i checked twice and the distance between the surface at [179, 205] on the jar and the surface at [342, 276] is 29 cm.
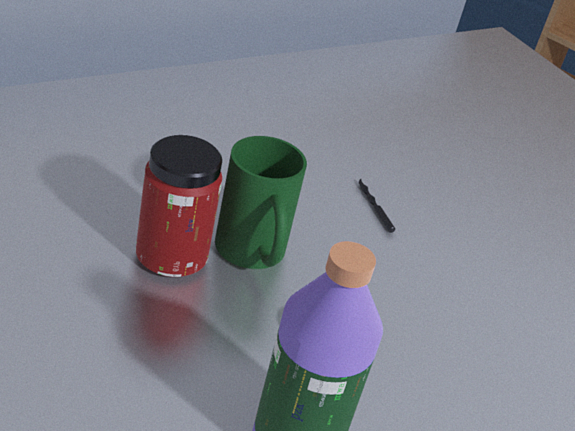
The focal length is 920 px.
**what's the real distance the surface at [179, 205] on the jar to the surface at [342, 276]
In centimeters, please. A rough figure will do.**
From what you told me, 29 cm.

